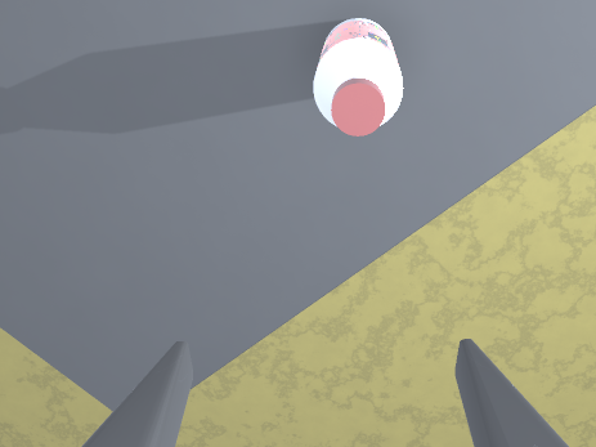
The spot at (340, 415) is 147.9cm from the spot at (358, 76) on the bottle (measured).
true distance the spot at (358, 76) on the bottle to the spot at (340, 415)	147.9cm
